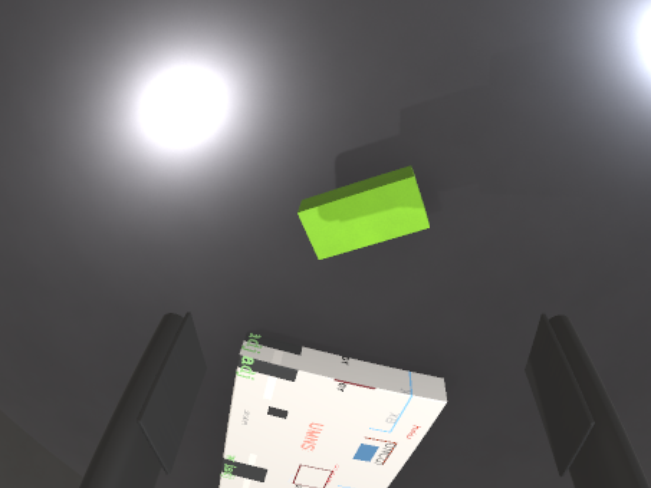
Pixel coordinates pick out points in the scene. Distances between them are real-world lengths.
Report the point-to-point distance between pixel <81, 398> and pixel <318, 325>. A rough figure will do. approx 22 cm
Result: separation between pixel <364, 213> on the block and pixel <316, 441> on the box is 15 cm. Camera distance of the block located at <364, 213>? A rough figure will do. The depth is 18 cm.
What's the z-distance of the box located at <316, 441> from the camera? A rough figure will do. 25 cm from the camera.
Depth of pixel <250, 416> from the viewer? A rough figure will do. 25 cm from the camera.
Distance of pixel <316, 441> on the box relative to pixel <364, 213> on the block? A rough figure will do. It comes to 15 cm.
